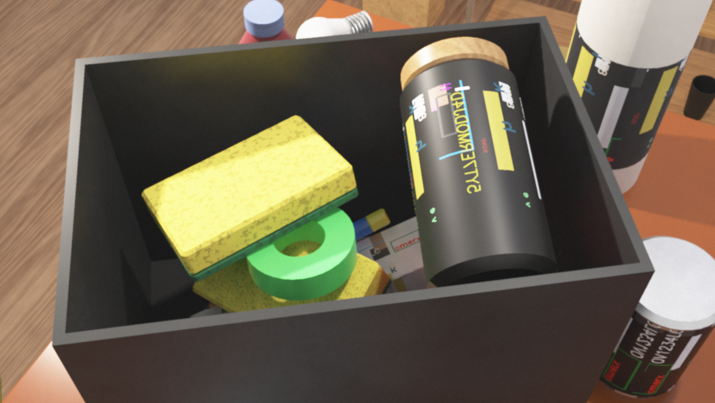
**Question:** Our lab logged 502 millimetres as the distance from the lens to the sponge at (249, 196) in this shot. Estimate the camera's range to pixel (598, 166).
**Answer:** That's 473 millimetres.

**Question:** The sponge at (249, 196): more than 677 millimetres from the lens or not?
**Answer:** No.

